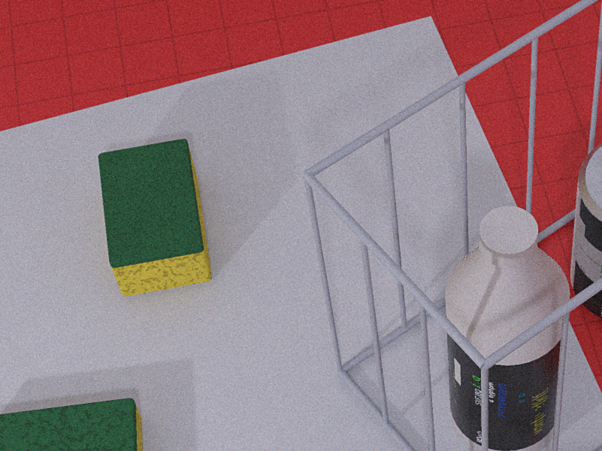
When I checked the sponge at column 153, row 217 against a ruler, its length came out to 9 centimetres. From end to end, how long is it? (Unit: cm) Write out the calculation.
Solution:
Real span ≈ 9.0 cm (given)
Answer: 9.0 cm
